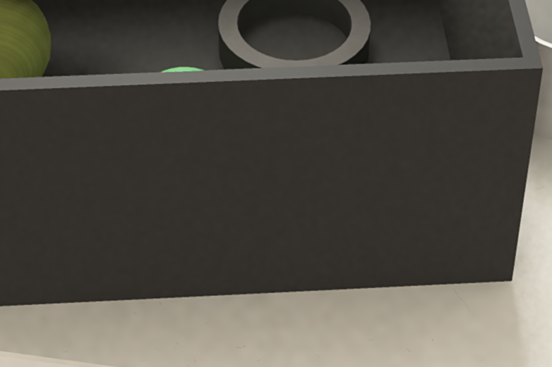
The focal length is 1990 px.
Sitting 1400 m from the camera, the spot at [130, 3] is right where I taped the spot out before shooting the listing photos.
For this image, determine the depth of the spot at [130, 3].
1400 m can't be right. It looks like about 1363 mm.
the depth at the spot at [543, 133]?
The spot at [543, 133] sits about 1277 mm away.
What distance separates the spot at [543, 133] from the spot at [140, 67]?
I get 267 mm.
